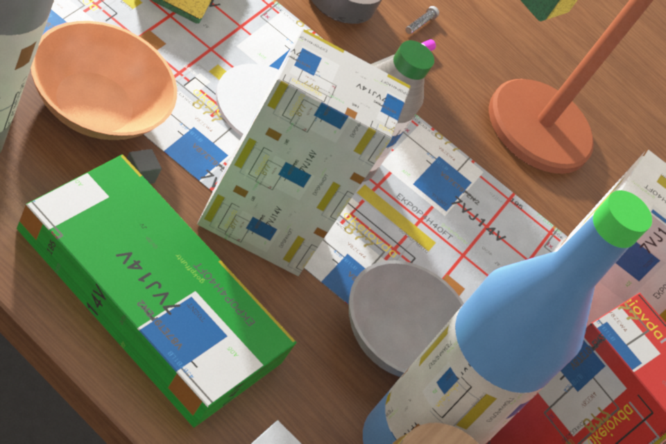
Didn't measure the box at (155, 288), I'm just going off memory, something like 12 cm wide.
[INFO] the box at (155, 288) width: 10 cm
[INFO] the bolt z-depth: 131 cm
